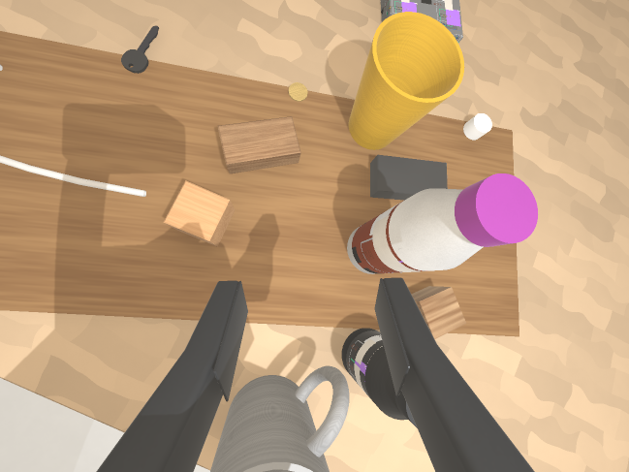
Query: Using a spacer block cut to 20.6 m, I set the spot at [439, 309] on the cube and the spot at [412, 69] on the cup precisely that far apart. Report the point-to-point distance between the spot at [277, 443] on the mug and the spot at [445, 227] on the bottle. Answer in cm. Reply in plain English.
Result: About 13.5 cm, straight-line.
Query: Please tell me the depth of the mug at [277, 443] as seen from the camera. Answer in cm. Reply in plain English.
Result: Somewhere near 13.3 cm.
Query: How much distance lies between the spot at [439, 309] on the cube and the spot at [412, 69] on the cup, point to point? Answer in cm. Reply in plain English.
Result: I think there's been a mix-up: it looks like 20.6 cm, not 20.6 m.
